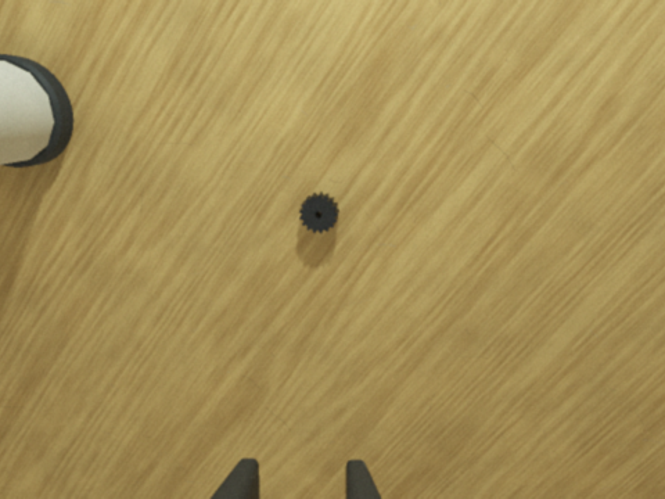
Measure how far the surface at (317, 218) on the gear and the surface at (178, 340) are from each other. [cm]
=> 18.9cm
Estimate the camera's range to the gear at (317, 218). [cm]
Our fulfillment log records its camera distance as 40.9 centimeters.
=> 40.9cm
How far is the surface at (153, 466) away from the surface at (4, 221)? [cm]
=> 28.6cm
